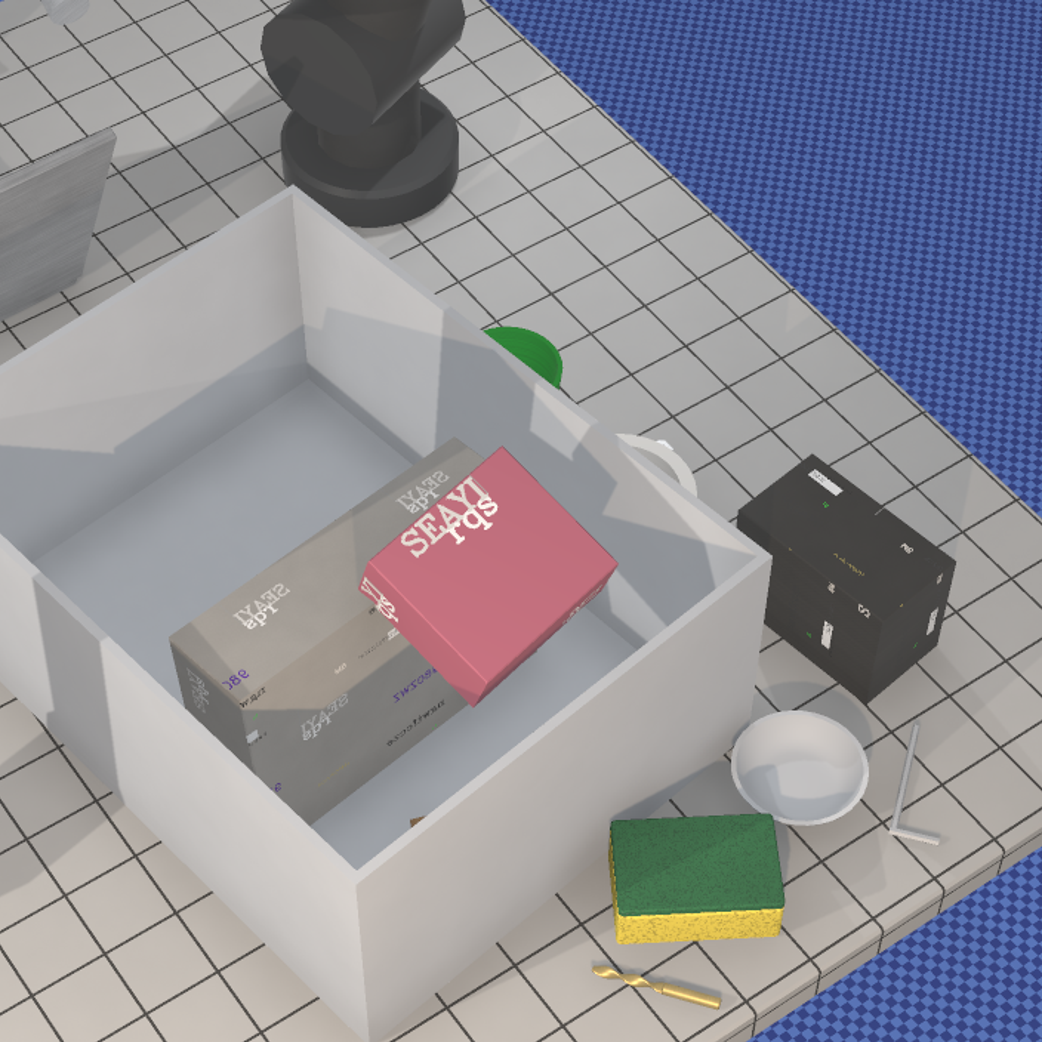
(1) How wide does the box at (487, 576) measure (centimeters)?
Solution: Approximately 11 cm
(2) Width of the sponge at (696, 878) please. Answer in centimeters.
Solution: Approximately 7 cm
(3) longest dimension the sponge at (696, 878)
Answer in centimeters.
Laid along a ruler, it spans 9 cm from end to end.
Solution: 9 cm
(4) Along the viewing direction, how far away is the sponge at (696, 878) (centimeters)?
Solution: Approximately 132 cm
